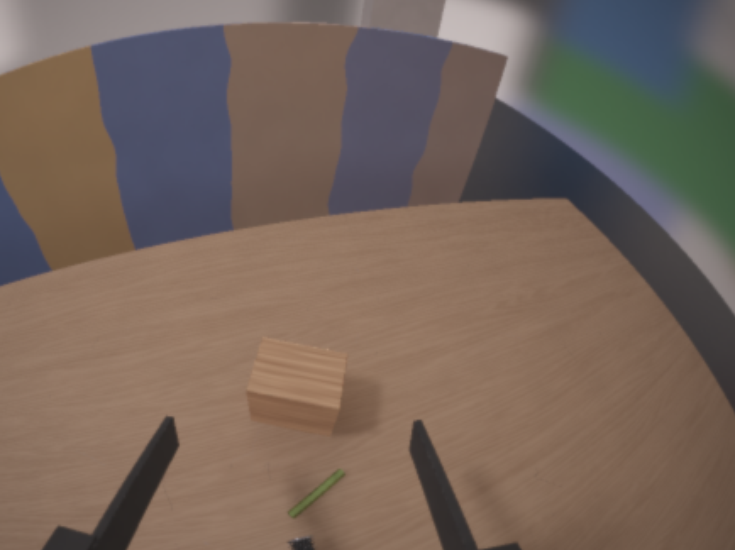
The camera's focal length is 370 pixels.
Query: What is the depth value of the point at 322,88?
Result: 532 mm.
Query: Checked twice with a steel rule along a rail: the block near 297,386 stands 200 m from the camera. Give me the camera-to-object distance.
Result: Roughly 198 mm. The 200 m figure must have the wrong number or unit.
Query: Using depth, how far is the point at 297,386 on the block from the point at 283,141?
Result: 477 mm.
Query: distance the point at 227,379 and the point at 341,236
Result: 190 mm.
